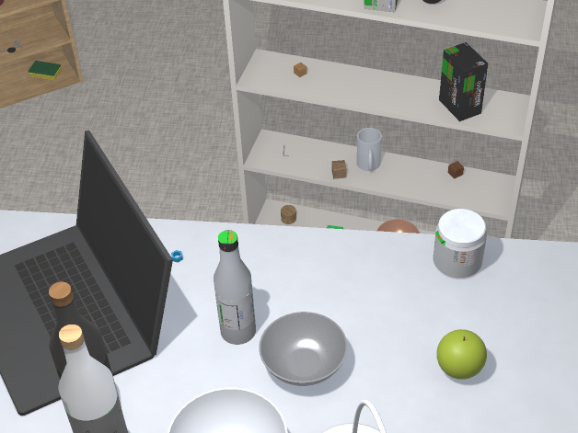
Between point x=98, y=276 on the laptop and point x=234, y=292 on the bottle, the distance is 0.32 m.
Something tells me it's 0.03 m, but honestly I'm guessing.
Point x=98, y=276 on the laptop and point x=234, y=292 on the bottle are 0.32 m apart.
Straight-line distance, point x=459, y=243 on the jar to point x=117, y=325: 0.59 m.
